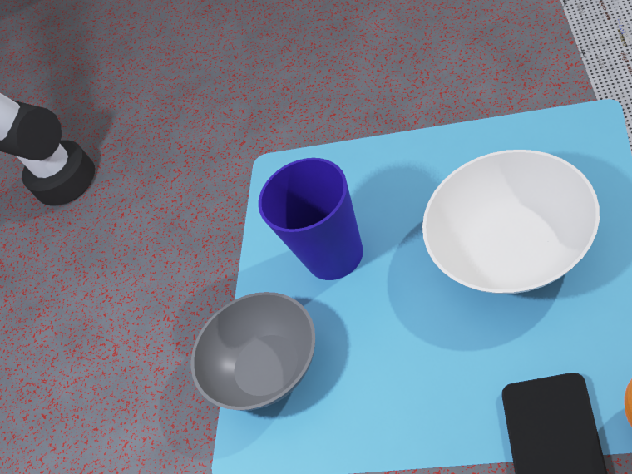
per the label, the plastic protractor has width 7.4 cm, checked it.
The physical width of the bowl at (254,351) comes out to 11 cm.
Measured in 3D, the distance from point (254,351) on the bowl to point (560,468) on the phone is 29.8 cm.
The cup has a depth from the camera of 77.7 cm.
